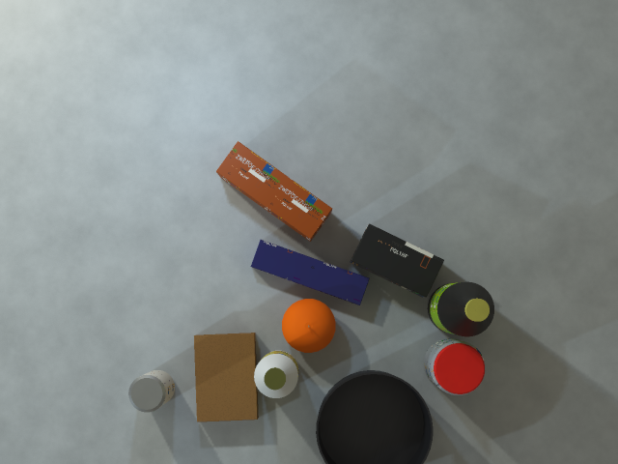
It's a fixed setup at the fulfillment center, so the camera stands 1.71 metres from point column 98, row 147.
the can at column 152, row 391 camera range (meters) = 1.58
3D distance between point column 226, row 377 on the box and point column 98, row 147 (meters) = 0.35
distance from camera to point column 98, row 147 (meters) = 1.71
